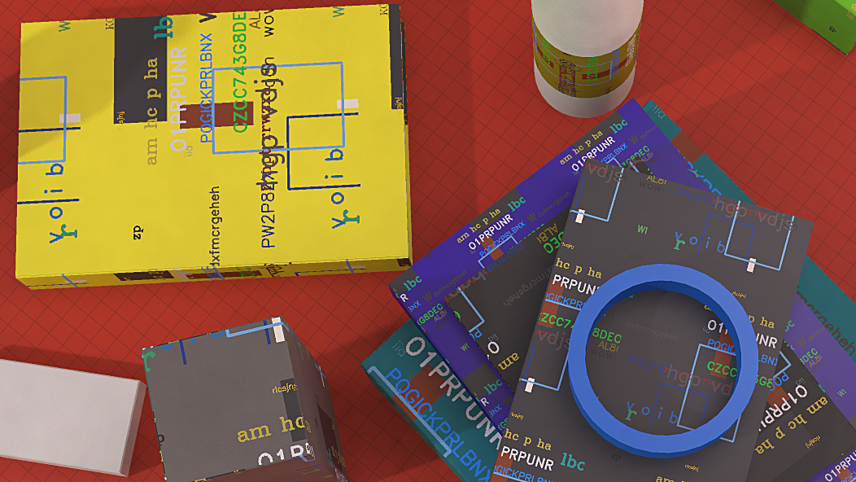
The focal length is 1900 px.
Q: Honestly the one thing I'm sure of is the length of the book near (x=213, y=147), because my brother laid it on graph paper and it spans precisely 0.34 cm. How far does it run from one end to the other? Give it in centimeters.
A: About 22.5 cm, going by the photo. Is 0.34 cm a typo?
